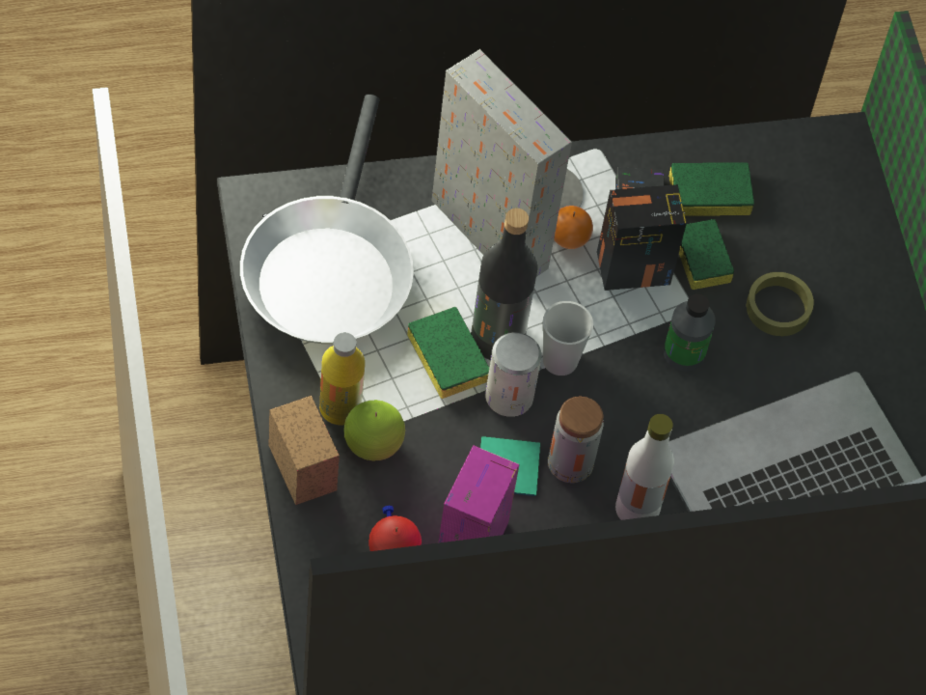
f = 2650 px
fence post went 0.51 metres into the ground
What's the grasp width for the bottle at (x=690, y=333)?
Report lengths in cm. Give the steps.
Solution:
Depth ≈ 362.4 cm
Edges: (669, 326), (710, 338)
Size in the image = √((710 - 669)² + (338 - 326)²) = 43 px
Physical size = depth × size in the image / focal length = 362.4 × 43 / 2650 = 5.9 cm
